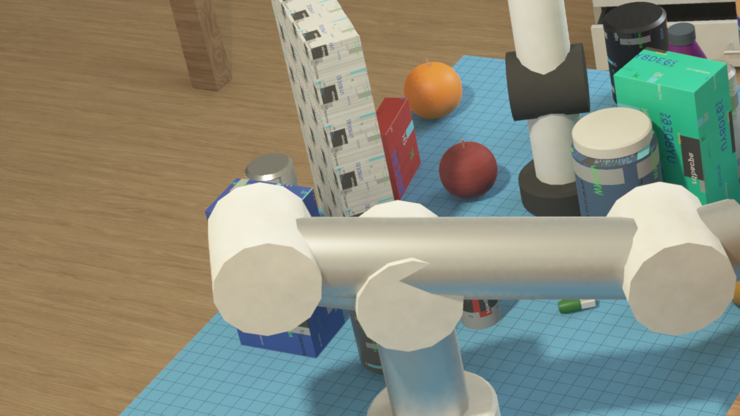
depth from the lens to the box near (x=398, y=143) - 2.3 m
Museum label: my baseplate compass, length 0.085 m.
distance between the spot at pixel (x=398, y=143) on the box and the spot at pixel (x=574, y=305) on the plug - 0.3 m
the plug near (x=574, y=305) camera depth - 2 m
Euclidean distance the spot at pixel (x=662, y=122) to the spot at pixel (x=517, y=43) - 0.2 m
